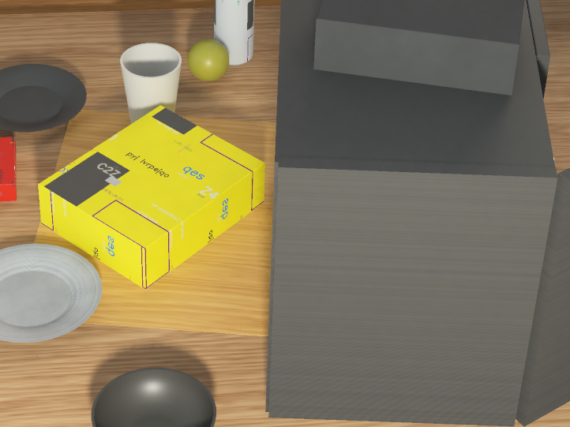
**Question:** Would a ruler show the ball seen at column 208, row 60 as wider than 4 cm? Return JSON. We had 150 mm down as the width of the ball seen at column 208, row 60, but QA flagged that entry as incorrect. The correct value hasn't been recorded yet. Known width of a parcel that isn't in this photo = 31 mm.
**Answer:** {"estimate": true}

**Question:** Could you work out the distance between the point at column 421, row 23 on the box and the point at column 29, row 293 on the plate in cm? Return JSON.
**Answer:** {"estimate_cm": 56}

